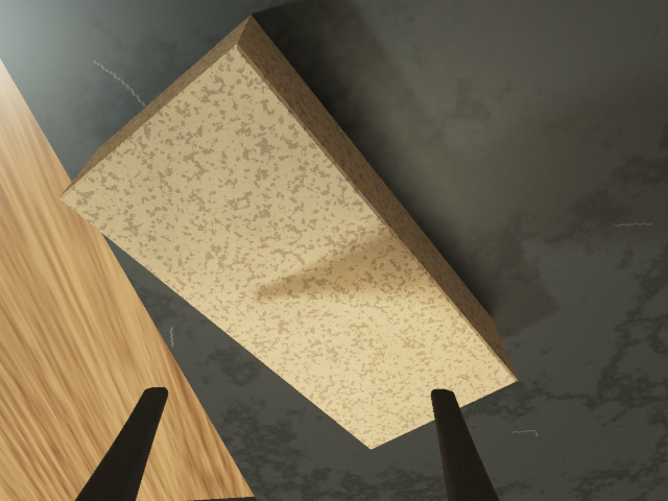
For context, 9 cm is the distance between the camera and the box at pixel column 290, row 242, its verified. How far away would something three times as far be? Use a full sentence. That would be 27 cm.
